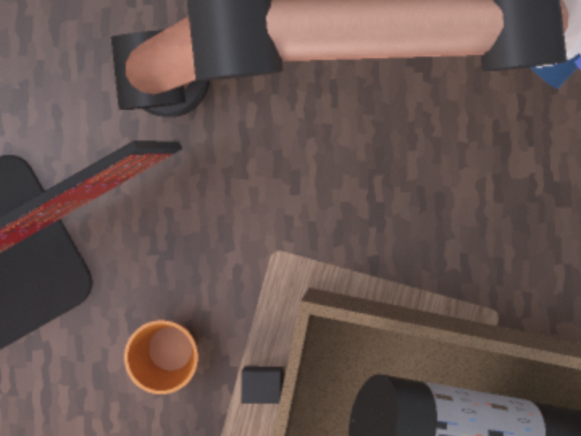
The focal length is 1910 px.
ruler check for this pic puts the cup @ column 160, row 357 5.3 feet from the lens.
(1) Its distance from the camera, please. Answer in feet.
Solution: 5.3 feet
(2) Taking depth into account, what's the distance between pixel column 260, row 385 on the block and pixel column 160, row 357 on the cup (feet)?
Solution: around 0.3 feet
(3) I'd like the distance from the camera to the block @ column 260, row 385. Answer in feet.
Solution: around 5.2 feet
